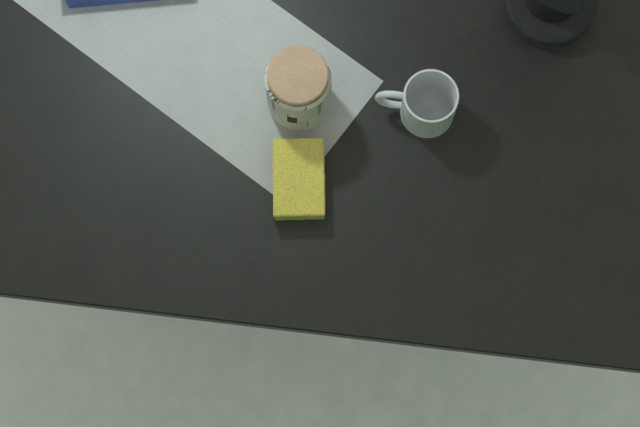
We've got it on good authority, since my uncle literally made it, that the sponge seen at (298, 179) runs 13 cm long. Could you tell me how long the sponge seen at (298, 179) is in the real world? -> 13 cm
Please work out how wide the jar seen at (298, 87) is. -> 10 cm
